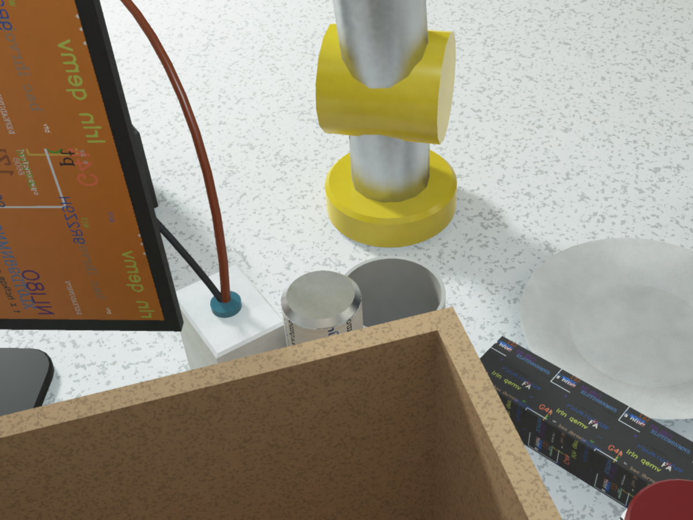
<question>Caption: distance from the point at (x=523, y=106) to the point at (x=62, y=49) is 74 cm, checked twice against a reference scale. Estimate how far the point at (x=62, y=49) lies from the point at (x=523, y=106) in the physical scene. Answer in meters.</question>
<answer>0.74 meters</answer>
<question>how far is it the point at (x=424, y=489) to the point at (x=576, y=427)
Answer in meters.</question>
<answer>0.161 meters</answer>
